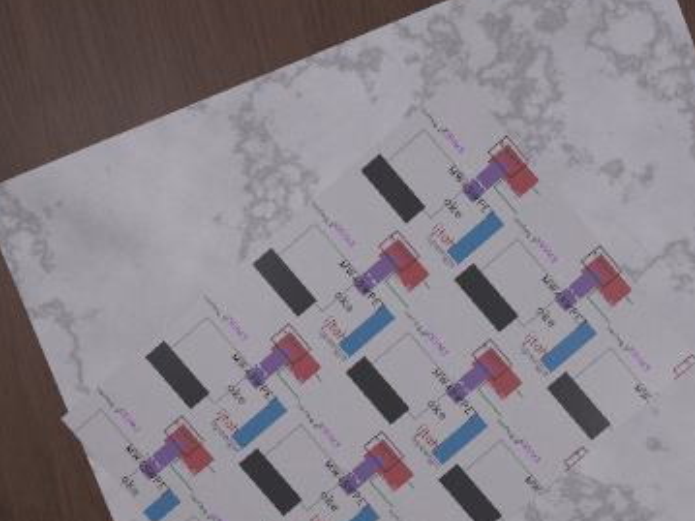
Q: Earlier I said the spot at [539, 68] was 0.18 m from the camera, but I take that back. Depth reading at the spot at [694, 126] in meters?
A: 0.346
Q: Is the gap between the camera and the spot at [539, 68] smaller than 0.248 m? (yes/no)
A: No
